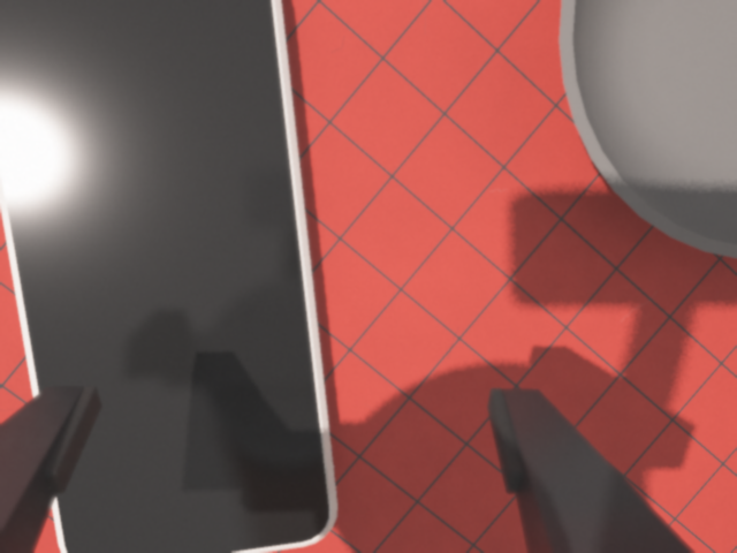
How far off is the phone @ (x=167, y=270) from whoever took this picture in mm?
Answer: 150 millimeters
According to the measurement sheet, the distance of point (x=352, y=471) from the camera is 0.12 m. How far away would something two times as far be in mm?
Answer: 240 millimeters
